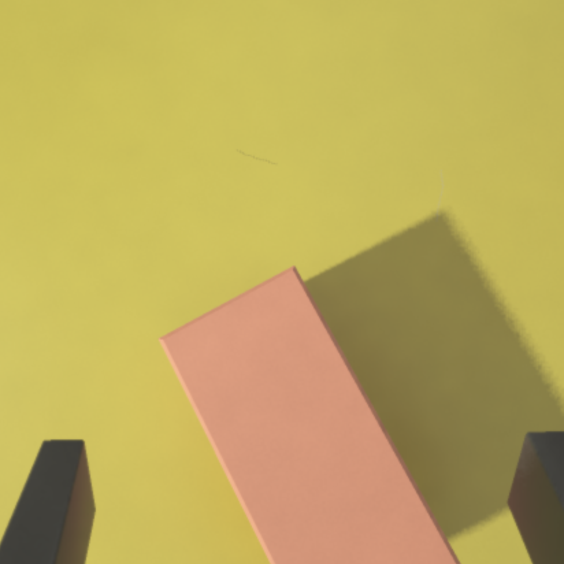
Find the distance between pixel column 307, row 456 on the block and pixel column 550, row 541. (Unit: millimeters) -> 77 mm
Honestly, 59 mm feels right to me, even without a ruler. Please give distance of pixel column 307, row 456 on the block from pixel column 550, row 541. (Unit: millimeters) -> 77 mm
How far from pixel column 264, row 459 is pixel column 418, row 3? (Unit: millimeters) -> 149 mm
